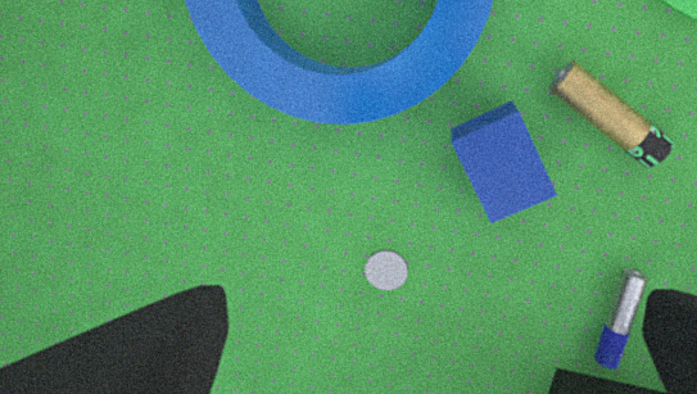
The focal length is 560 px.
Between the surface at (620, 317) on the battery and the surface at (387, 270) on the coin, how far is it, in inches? roughly 4 inches
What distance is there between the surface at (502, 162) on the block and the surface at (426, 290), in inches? approx 3 inches
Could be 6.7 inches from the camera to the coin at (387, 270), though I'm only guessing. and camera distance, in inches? It's about 9.9 inches away.
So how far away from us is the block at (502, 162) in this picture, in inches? Somewhere near 8.1 inches.
